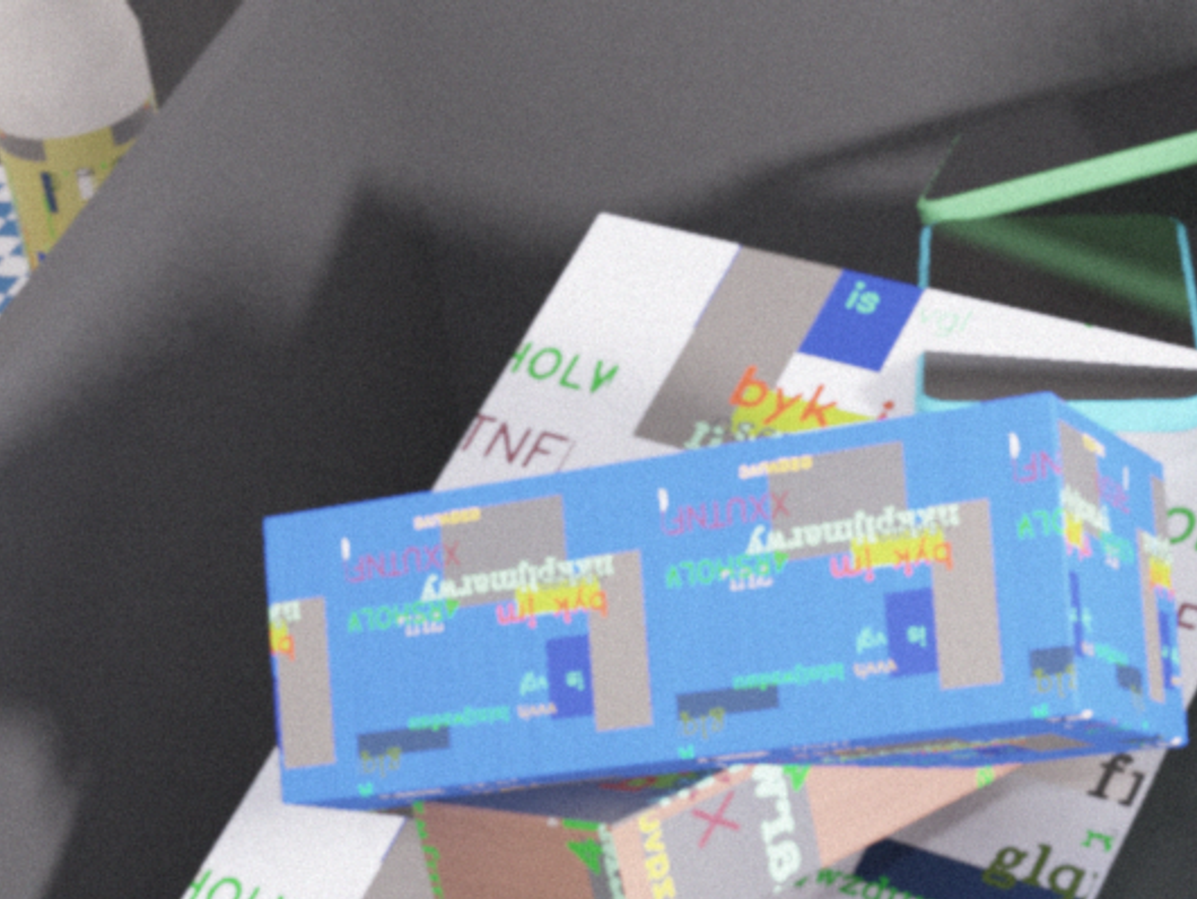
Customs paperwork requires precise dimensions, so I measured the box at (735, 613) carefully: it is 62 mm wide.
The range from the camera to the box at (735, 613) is 622 mm.
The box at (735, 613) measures 62 mm across.
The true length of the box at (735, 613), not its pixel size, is 184 mm.
